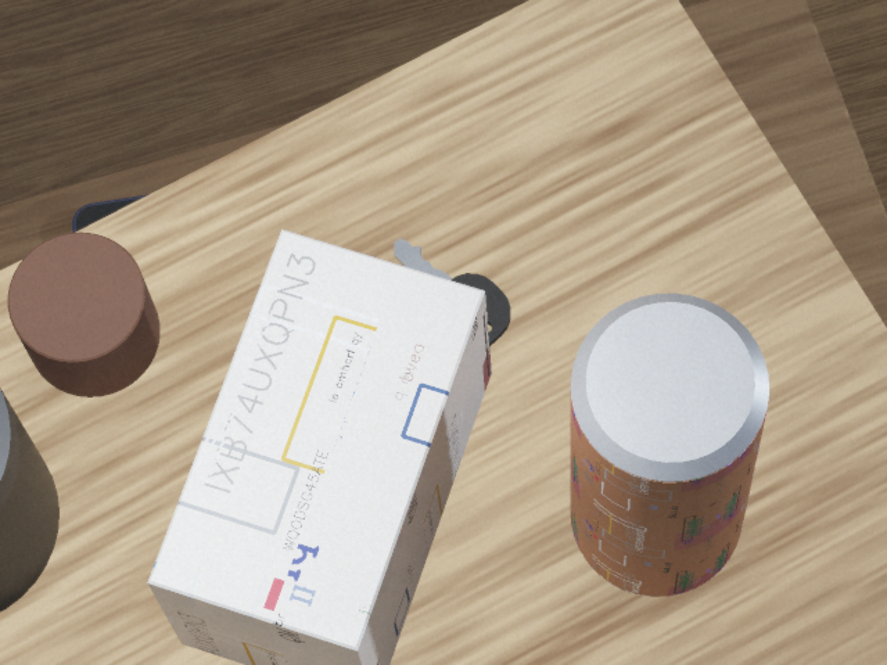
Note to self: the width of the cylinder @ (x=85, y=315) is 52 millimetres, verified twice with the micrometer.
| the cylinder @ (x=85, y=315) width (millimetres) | 52 |
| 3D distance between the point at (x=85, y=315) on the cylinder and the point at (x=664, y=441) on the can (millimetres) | 265 |
